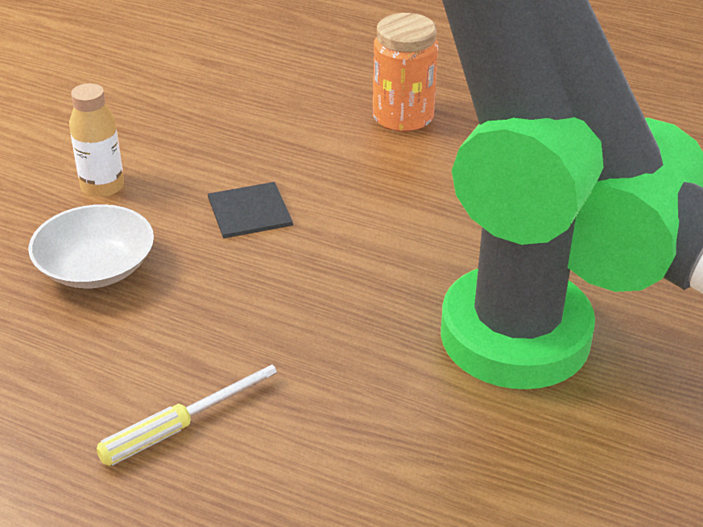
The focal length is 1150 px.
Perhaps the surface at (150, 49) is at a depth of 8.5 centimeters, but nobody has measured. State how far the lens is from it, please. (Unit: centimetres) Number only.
136.8
